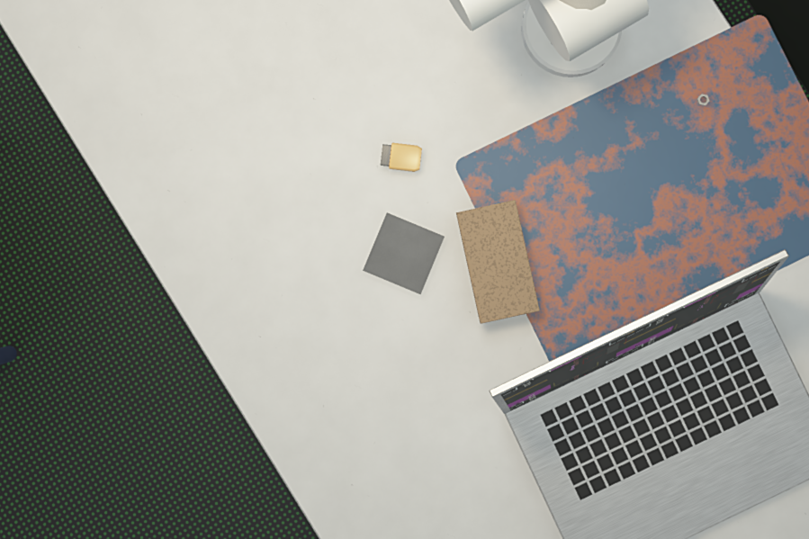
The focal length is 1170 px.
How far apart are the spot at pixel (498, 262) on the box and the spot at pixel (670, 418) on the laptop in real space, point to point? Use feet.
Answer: 0.9 feet
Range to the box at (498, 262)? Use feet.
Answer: 4.6 feet
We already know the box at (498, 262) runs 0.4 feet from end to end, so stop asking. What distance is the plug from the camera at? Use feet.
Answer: 4.2 feet
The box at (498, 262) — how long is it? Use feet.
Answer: 0.4 feet
